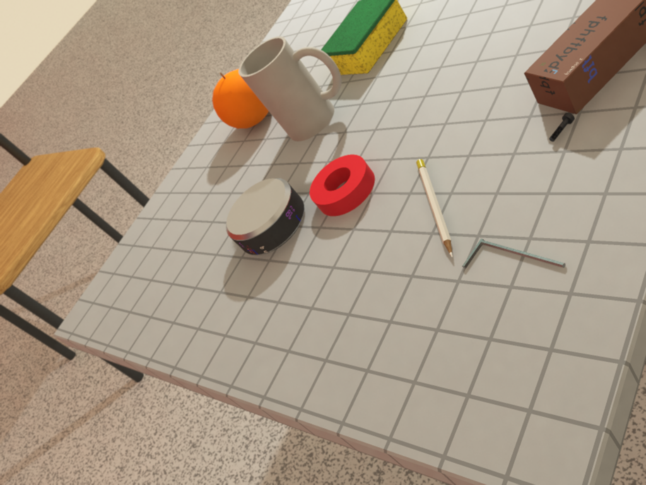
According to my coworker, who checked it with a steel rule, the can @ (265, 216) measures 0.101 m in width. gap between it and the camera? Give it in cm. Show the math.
Actual size ≈ 10.1 cm, as given
Endpoints: (238, 244), (293, 189)
Apparent size = √((293 − 238)² + (244 − 189)²) = 78 px
Focal length ≈ 650 px
Distance from the camera = focal length × actual size / apparent size = 650 × 10.1 / 78 = 84.2 cm
